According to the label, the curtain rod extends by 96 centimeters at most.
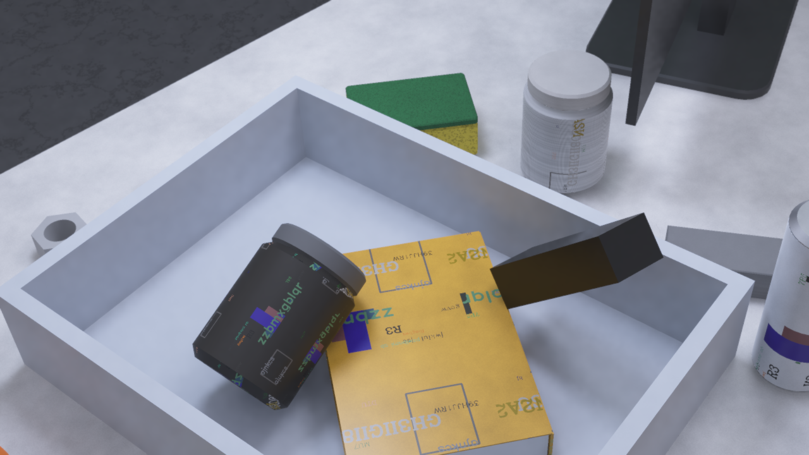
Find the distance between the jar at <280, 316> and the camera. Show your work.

Actual size ~ 7.3 cm
Endpoints: (235, 283), (328, 345)
Apparent size = sqrt((328 - 235)**2 + (345 - 283)**2) = 112 px
Focal length ~ 1080 px
Distance = focal length * actual size / apparent size = 1080 * 7.3 / 112 = 70.4 cm
